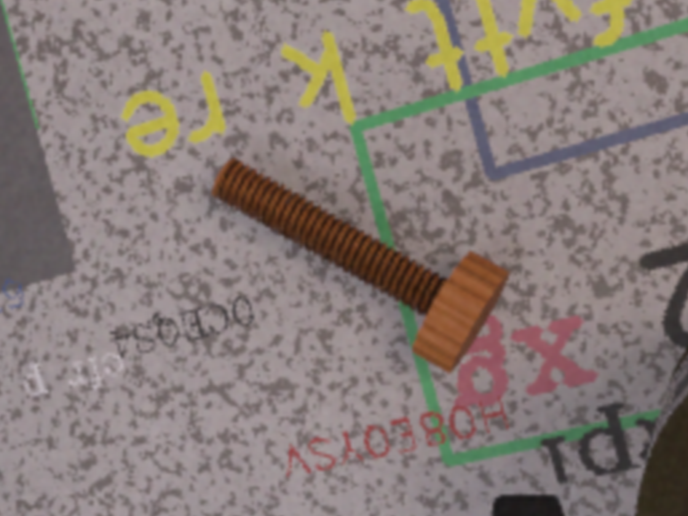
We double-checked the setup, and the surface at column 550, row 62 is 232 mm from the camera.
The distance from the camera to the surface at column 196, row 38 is 246 mm.
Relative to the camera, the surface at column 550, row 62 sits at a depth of 232 mm.
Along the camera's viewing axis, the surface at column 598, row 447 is 235 mm out.
